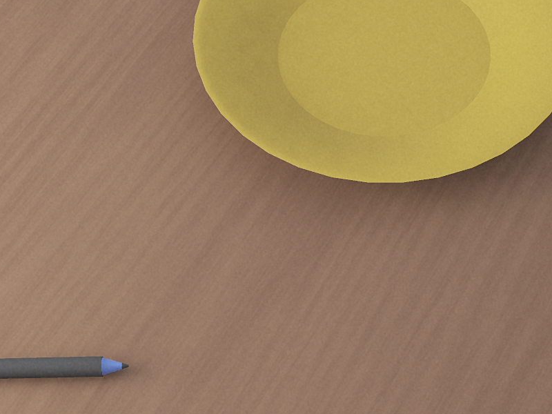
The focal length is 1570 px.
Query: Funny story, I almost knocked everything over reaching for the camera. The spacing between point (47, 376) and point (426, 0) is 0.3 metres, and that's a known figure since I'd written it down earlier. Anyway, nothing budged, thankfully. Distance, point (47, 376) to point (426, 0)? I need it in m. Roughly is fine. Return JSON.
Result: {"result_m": 0.3}
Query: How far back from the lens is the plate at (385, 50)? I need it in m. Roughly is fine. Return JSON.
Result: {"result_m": 0.84}
